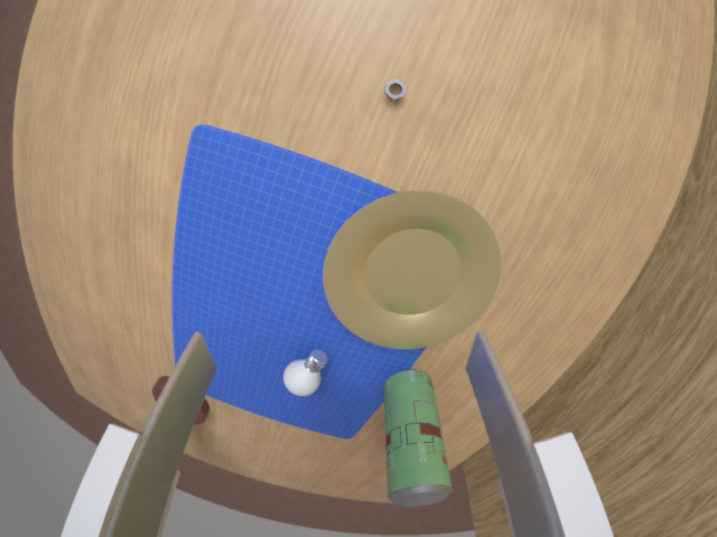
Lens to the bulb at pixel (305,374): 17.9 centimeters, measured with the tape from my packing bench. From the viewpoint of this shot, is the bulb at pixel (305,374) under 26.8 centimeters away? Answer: yep
